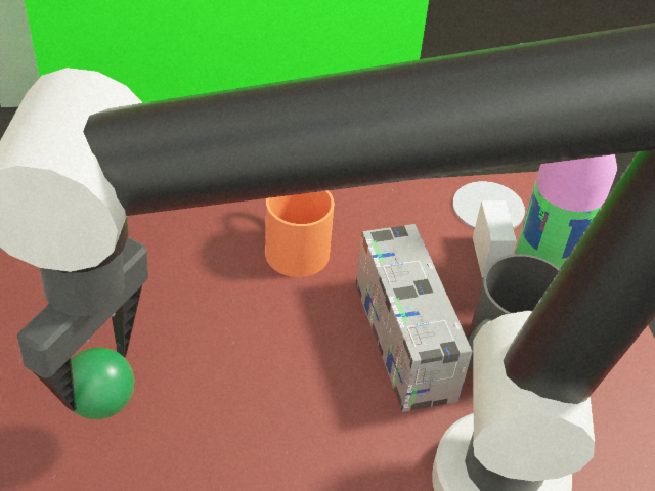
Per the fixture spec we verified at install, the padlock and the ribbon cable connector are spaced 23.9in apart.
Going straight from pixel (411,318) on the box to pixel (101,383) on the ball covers 12.2in.
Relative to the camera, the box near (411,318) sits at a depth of 37.5in.
